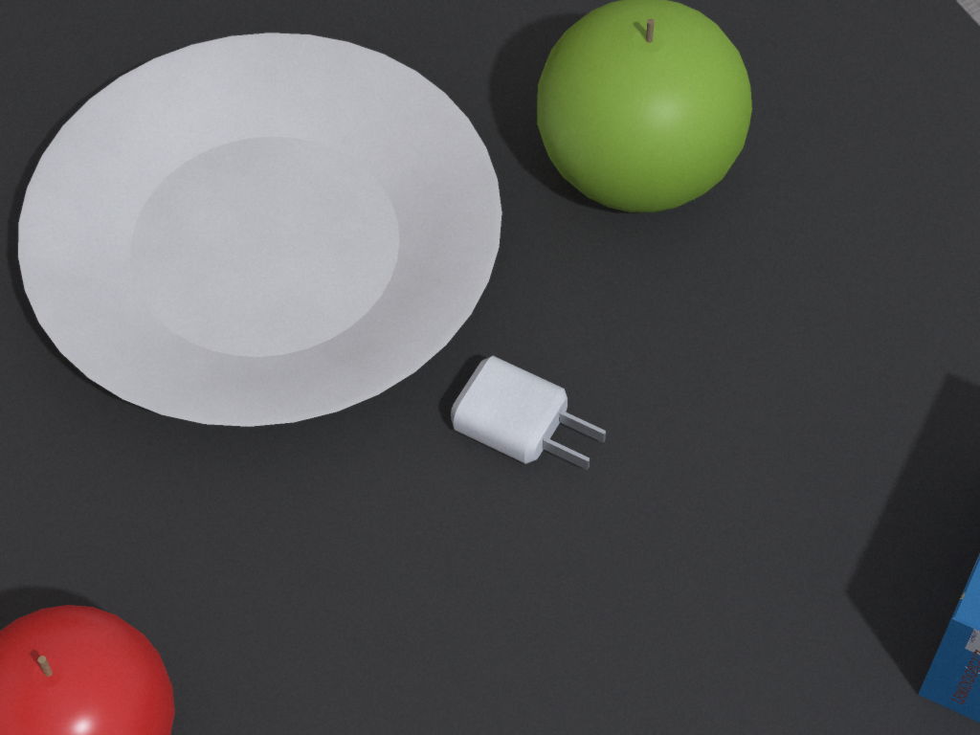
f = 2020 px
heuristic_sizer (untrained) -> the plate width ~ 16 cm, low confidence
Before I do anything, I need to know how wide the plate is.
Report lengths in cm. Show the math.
Distance ≈ 76.3 cm
Edge pixels: (18, 251), (501, 207)
Span in pixels = √((501 - 18)² + (251 - 207)²) = 485 px
Physical span = distance × span in pixels / focal length = 76.3 × 485 / 2020 = 18.3 cm
